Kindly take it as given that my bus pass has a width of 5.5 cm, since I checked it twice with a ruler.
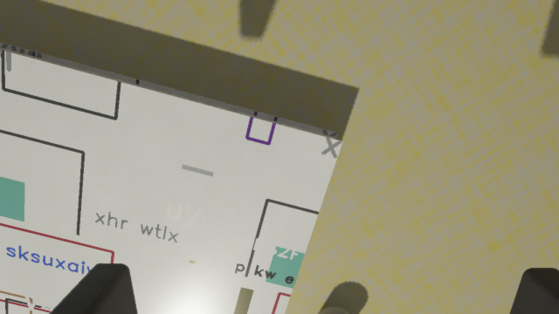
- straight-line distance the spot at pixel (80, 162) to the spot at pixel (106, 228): 3.1 cm
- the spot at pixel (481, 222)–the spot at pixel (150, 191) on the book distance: 15.1 cm
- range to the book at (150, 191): 12.8 cm
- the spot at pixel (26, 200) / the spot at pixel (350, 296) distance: 15.8 cm
